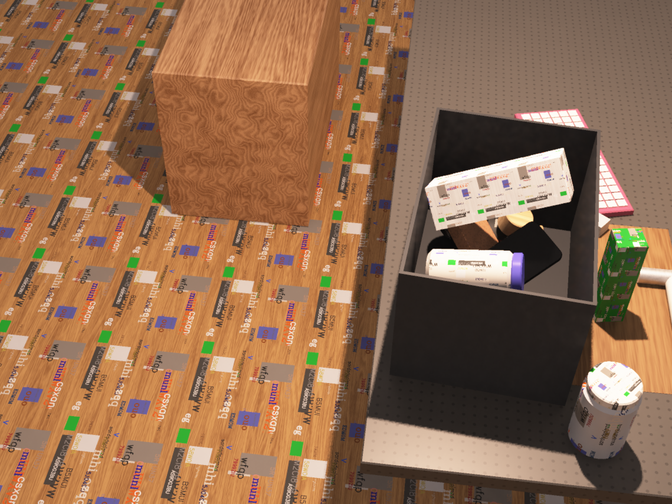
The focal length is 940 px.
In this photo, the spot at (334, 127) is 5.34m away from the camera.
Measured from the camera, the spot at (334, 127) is 5.34m away.
